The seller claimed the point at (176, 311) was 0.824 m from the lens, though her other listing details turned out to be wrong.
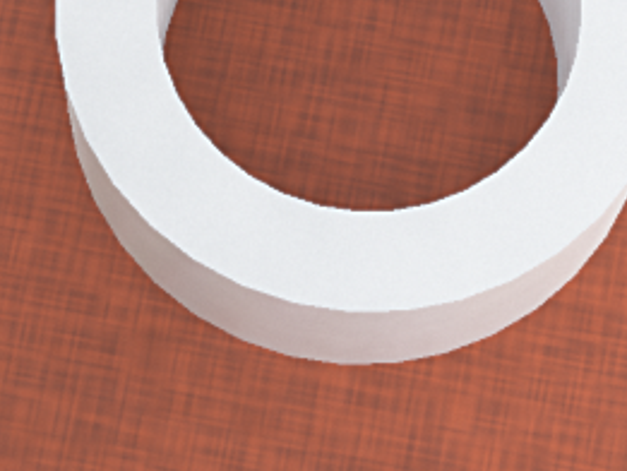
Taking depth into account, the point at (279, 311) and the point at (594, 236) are 0.061 m apart.
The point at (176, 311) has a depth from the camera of 0.686 m.
